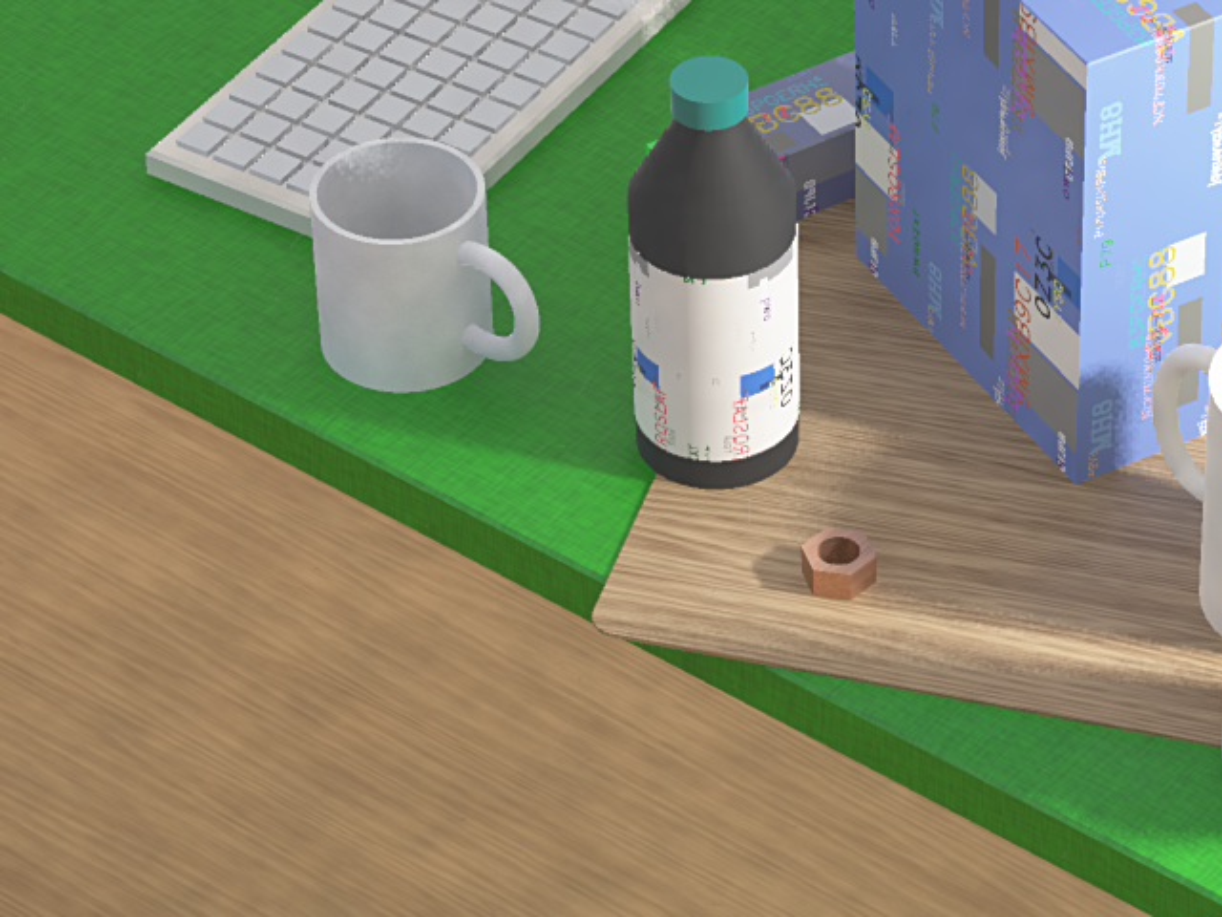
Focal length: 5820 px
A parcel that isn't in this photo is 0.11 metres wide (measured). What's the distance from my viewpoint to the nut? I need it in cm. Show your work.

True size ≈ 2.8 cm
Opposite edges: (802, 564), (875, 564)
Apparent size = 875 − 802 = 73 px
Depth = focal length × true size ÷ apparent size = 5820 × 2.8 ÷ 73 = 223.2 cm
